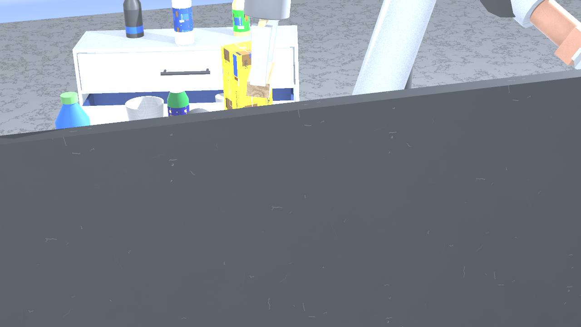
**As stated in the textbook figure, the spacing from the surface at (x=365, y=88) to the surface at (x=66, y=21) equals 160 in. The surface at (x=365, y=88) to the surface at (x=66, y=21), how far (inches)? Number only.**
160

